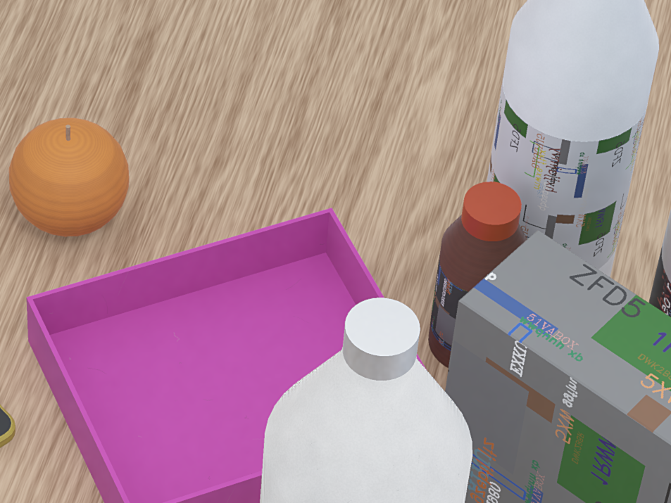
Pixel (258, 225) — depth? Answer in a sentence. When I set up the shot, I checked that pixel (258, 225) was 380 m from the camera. 380 m can't be right. It looks like about 1.52 m.
